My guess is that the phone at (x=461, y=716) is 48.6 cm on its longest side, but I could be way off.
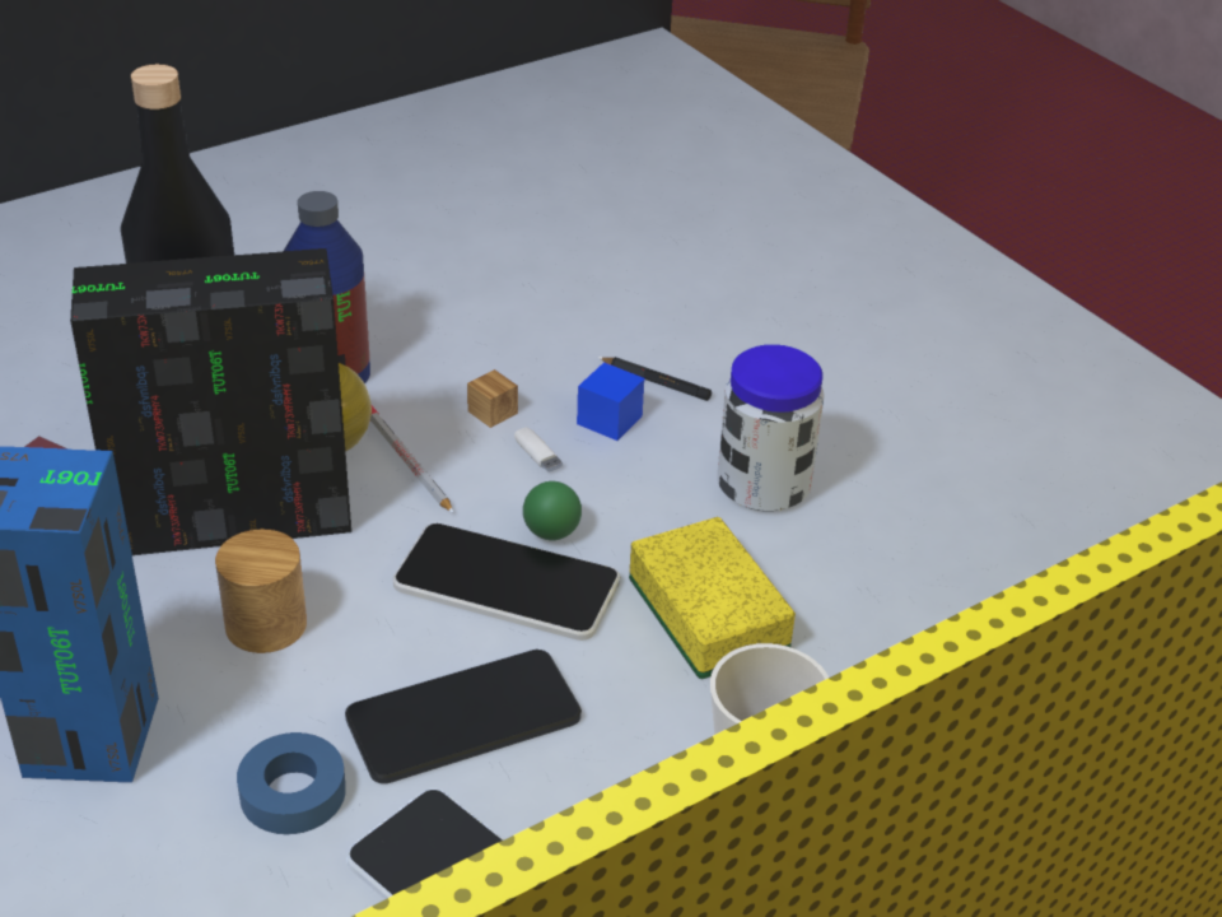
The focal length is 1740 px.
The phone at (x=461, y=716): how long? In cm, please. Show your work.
Depth ≈ 111.3 cm
Endpoints: (358, 747), (566, 682)
Apparent size = √((566 - 358)² + (747 - 682)²) = 218 px
True size = depth · apparent size / focal length = 111.3 · 218 / 1740 = 13.9 cm
